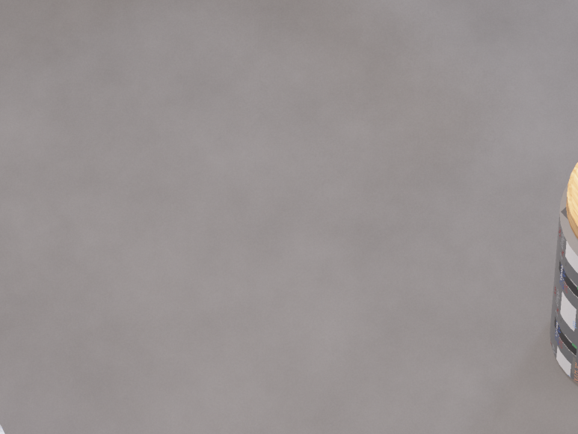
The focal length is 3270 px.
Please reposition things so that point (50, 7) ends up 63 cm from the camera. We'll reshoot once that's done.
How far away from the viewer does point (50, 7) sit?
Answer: 175 cm
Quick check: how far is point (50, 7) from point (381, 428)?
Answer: 31 cm
